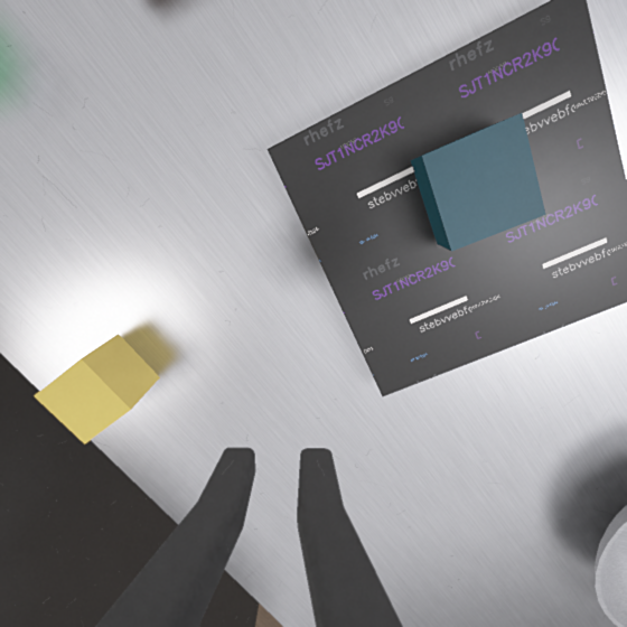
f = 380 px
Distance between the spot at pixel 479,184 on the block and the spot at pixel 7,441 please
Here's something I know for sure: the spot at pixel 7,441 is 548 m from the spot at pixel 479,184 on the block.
About 548 mm, going by the photo. Is 548 m a typo?
